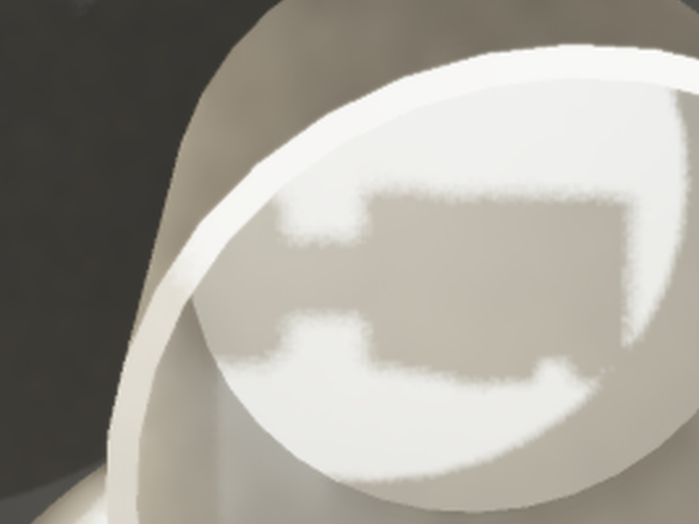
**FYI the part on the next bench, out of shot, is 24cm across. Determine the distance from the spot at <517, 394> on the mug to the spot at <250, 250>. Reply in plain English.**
Looks like 4.5cm.

